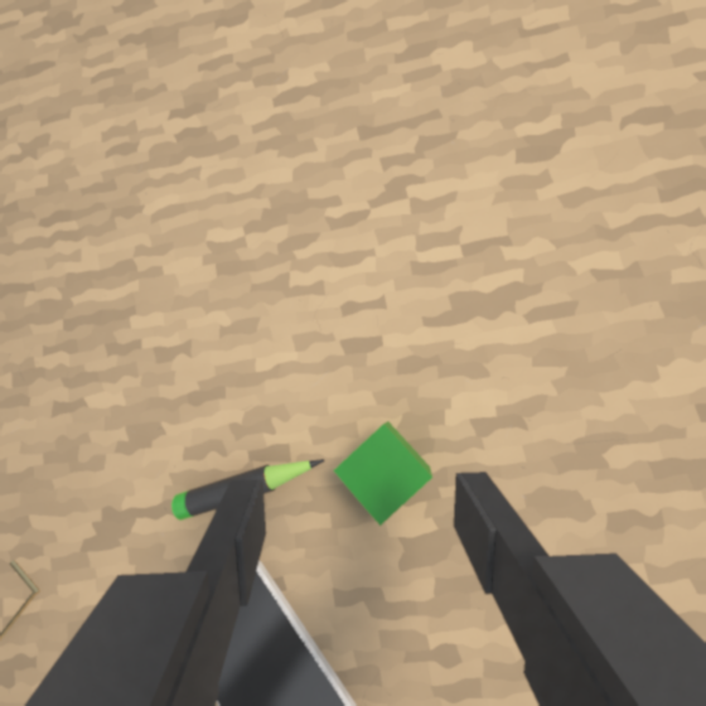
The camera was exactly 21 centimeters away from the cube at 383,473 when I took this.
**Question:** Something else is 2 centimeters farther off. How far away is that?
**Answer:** 23 centimeters

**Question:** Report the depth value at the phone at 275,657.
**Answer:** about 23.5 centimeters

